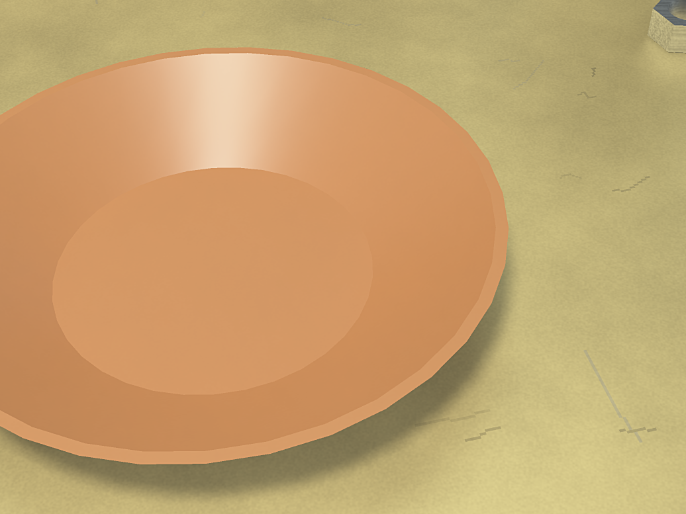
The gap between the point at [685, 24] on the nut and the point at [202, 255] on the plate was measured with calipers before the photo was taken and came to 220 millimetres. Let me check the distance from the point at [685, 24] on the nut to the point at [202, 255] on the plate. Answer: 220 millimetres
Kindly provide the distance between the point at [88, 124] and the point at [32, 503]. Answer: approximately 144 millimetres
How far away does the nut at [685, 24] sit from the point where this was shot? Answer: approximately 433 millimetres
